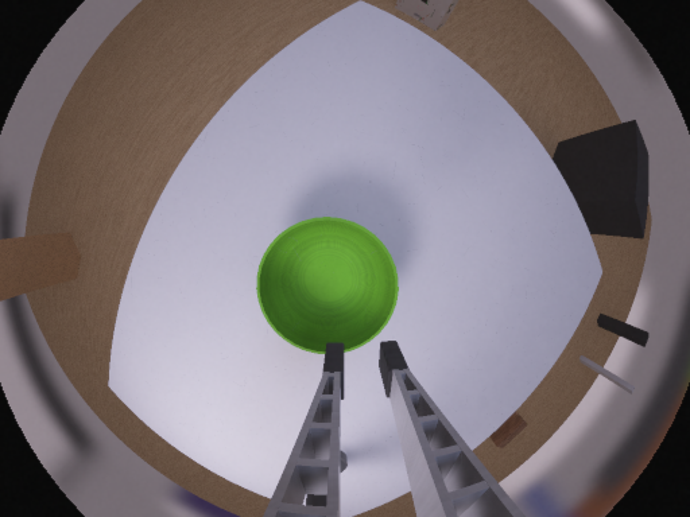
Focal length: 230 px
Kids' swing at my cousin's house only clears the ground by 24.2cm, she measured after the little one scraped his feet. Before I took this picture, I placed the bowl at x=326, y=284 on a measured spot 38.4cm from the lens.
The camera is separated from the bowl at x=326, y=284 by 38.4cm.
